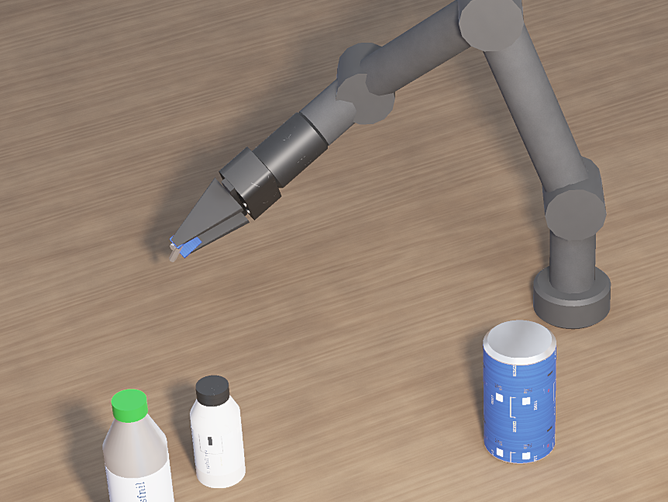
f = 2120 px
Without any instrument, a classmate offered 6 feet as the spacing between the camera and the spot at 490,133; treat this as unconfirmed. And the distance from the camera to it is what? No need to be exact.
8 feet

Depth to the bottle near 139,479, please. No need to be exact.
6 feet

